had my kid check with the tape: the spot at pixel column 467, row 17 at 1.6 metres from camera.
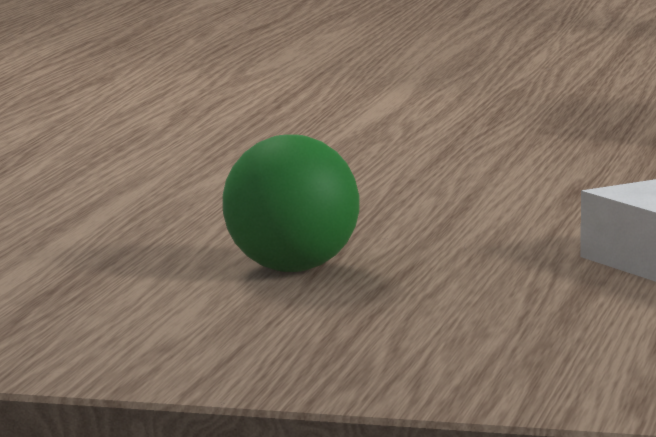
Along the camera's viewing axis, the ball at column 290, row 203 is 0.94 metres out.
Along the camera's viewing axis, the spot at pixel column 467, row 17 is 1.6 metres out.
